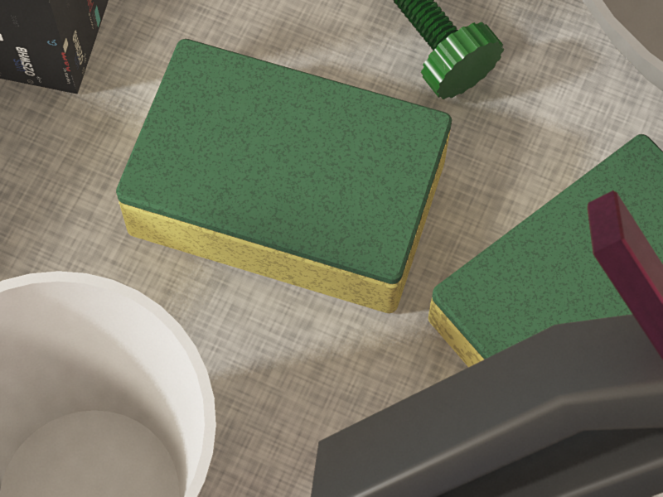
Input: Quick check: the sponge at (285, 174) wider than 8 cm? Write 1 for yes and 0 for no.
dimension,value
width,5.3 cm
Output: 0
